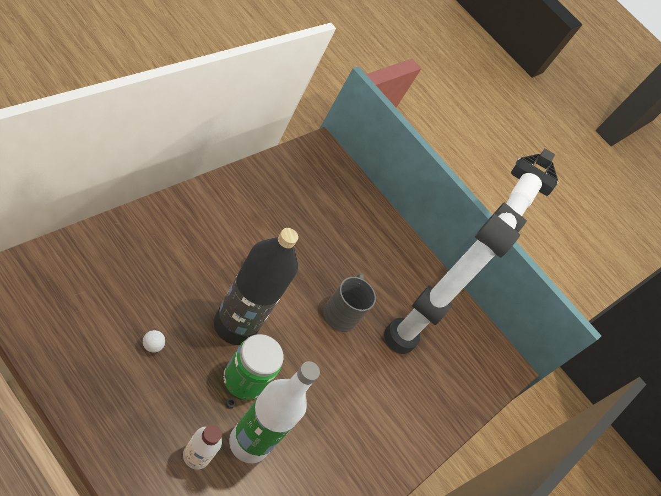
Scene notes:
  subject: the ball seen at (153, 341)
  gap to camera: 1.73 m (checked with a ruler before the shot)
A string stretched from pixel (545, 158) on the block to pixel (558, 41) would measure 3.4 m.
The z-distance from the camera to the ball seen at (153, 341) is 1.73 m.
